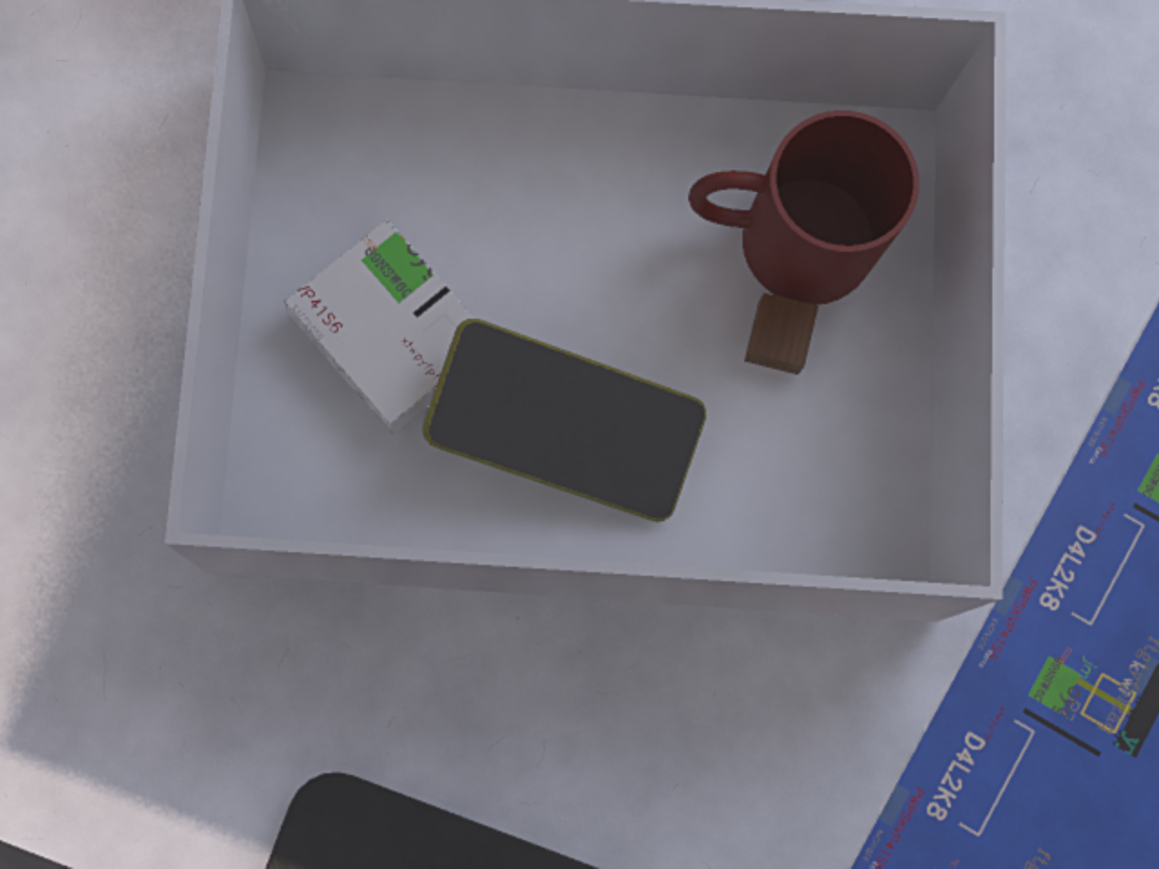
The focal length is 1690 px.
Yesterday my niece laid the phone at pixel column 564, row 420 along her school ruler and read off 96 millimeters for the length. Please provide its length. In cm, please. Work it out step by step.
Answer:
Physical size ≈ 9.6 cm, as given
Answer: 9.6 cm
